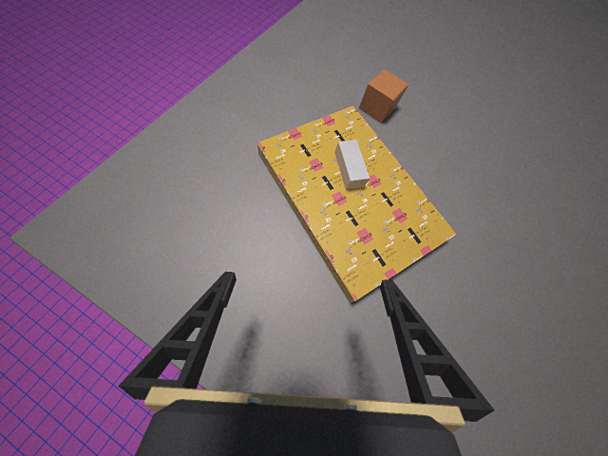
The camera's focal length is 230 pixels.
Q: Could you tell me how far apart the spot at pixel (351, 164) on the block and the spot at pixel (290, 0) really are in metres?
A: From the spot at pixel (351, 164) on the block to the spot at pixel (290, 0) it is 1.97 m.
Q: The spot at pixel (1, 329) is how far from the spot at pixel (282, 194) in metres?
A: The distance from the spot at pixel (282, 194) to the spot at pixel (1, 329) is 1.165 m.
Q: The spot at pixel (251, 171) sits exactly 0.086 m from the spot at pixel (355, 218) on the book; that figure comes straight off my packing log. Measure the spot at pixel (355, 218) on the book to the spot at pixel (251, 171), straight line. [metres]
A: Going straight from the spot at pixel (355, 218) on the book to the spot at pixel (251, 171) covers 0.086 m.
